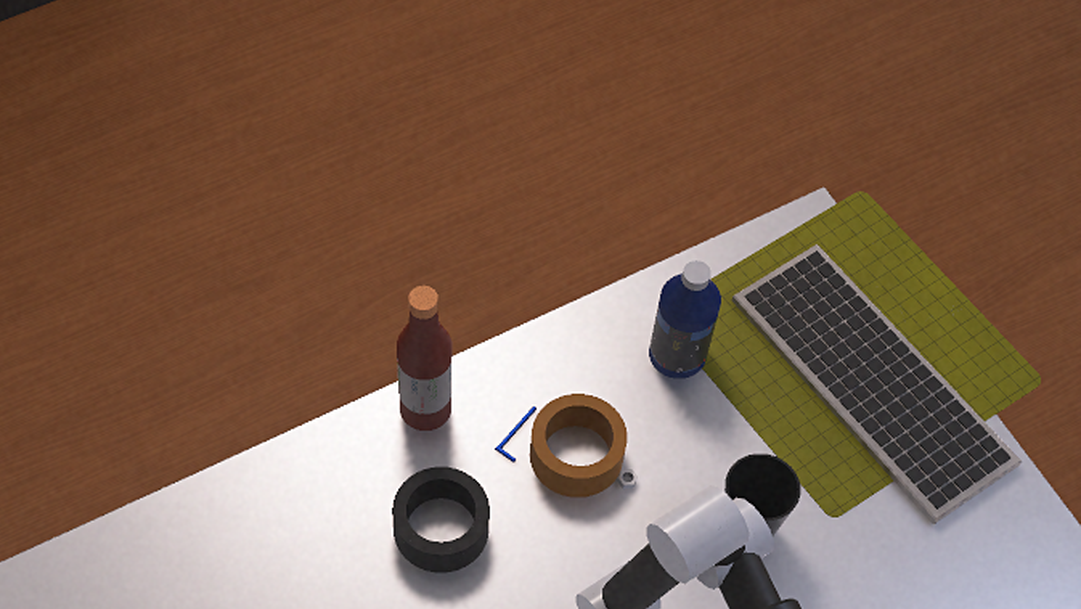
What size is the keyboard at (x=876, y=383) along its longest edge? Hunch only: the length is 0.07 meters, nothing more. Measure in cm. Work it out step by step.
Distance: about 196.5 cm
Opposite edges: (776, 270), (977, 493)
Apparent size = sqrt((977 - 776)^2 + (493 - 270)^2) = 300 px
Focal length: about 1710 px
Physical size = distance * apparent size / focal length = 196.5 * 300 / 1710 = 34.5 cm
